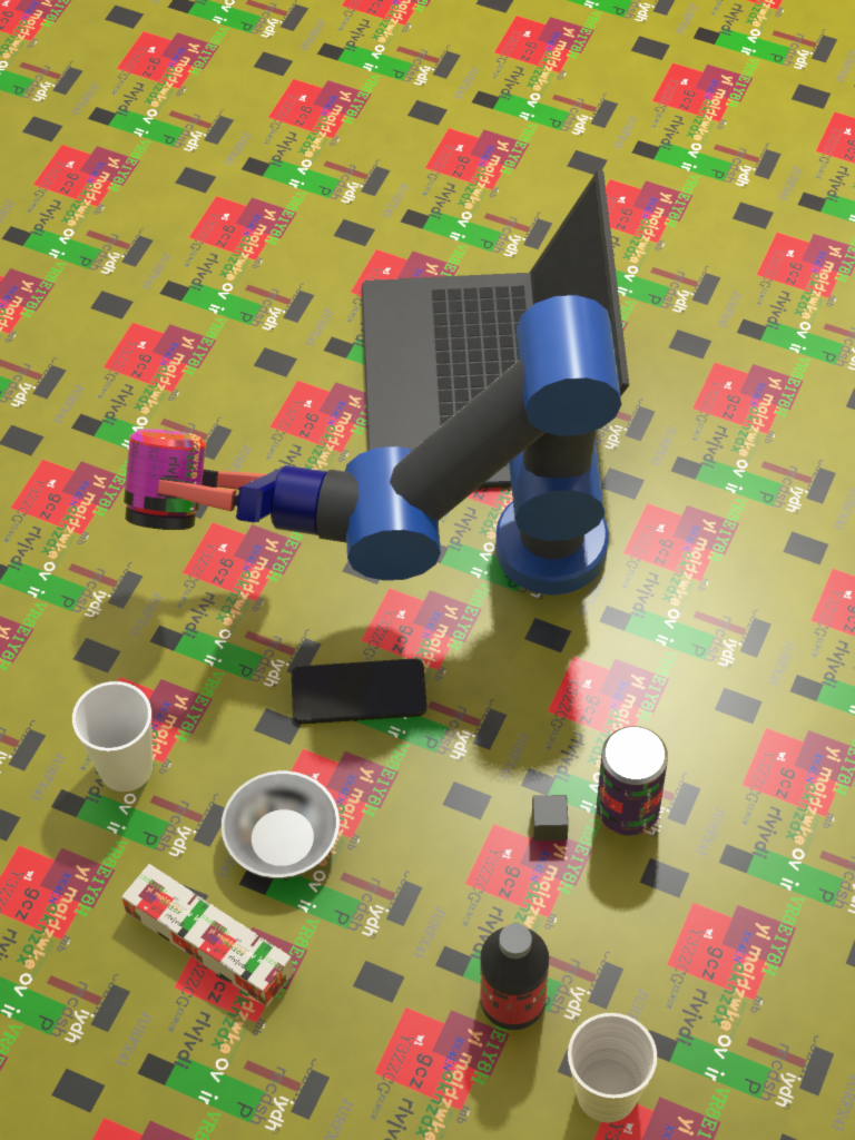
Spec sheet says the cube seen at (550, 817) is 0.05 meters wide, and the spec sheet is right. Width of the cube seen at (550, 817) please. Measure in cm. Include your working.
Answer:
True size = 5.0 cm (from the question)
There's nothing to calculate: the width is 5.0 cm.
